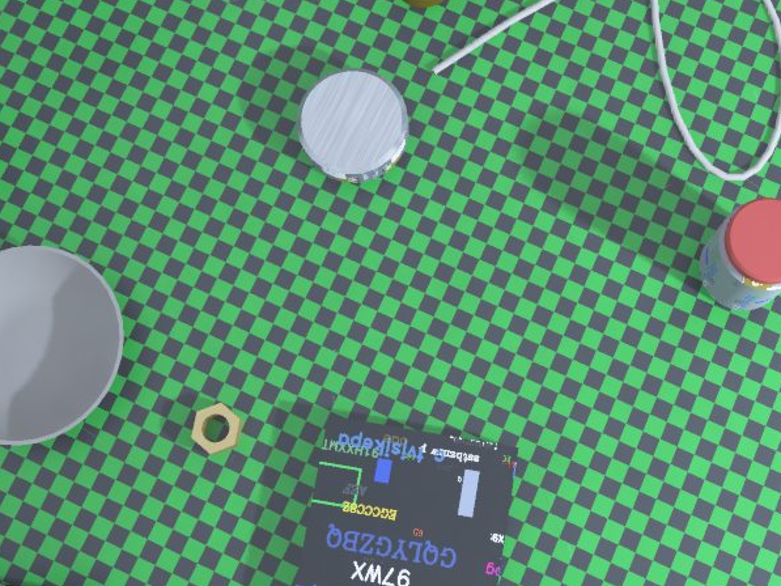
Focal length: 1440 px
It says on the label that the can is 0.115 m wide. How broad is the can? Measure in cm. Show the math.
Physical size ≈ 11.5 cm (as stated)
Answer: 11.5 cm
